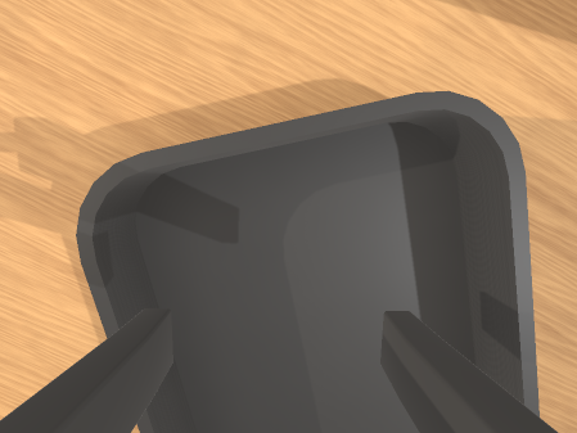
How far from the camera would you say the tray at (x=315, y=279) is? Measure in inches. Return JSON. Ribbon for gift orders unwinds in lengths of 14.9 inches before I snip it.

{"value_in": 7.8}

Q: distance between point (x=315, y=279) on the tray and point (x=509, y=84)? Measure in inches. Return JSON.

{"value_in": 6.1}

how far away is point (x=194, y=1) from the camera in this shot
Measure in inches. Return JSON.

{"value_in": 6.8}

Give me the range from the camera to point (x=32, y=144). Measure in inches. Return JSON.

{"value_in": 7.2}

